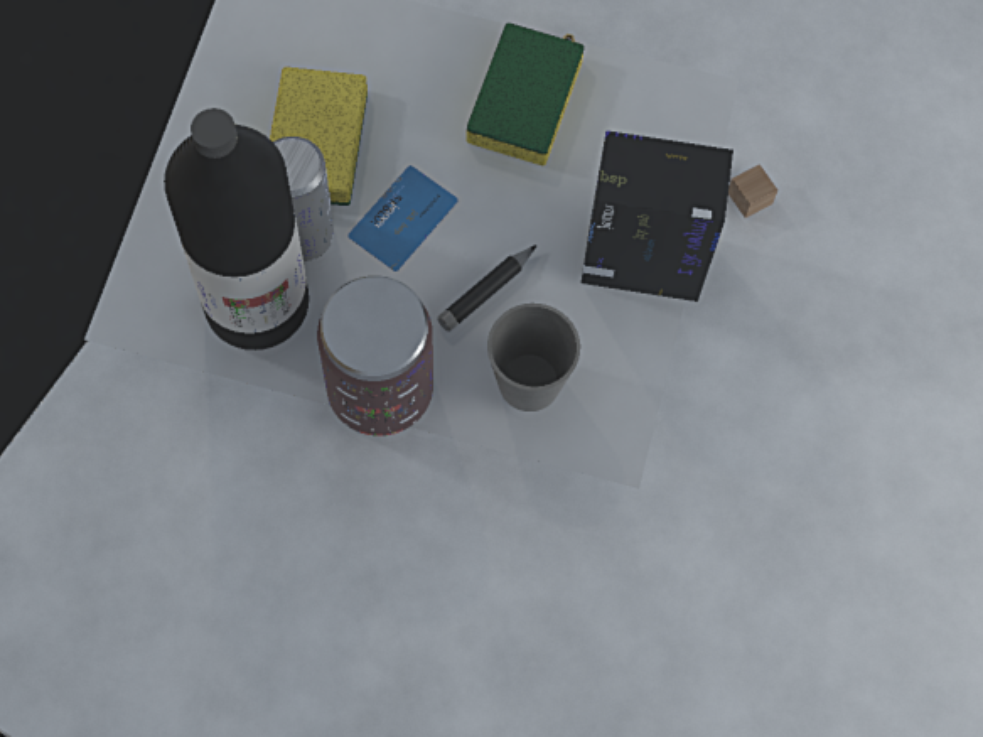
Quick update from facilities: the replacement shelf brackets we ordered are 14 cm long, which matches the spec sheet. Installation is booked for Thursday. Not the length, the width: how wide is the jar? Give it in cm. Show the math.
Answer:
Depth ≈ 135.7 cm
Endpoints: (321, 355), (432, 355)
Span in the image = 432 - 321 = 111 px
Focal length ≈ 1820 px
True span = depth × span in the image / focal length = 135.7 × 111 / 1820 = 8.3 cm
